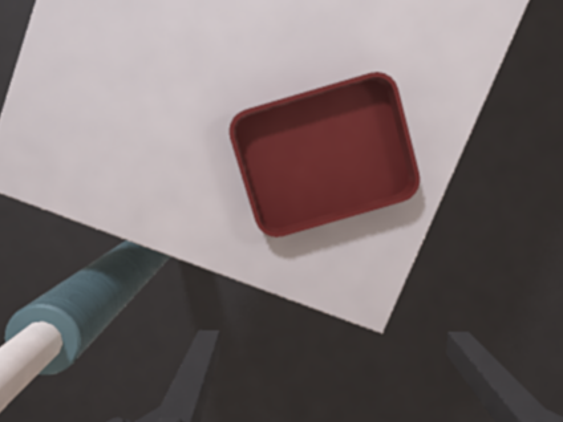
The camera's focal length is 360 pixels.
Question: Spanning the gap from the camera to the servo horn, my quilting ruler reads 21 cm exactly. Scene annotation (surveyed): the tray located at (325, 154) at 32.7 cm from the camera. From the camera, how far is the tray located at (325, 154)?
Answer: From what you told me, 32.7 cm.

